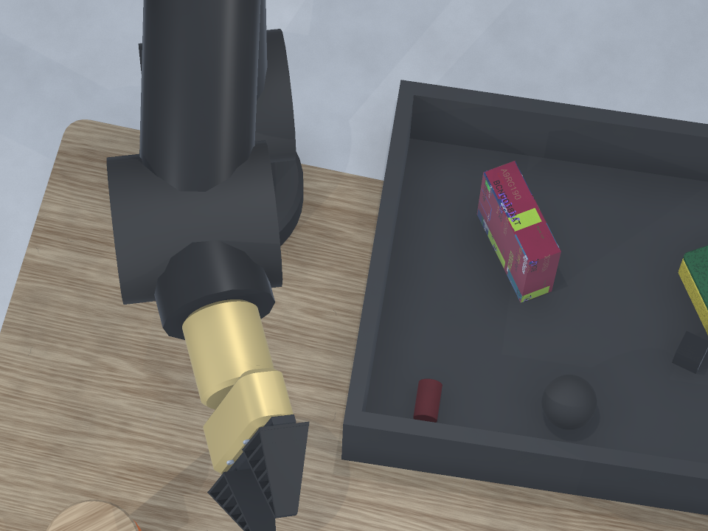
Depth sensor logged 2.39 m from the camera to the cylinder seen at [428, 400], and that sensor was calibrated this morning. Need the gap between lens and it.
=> 2.39 m.
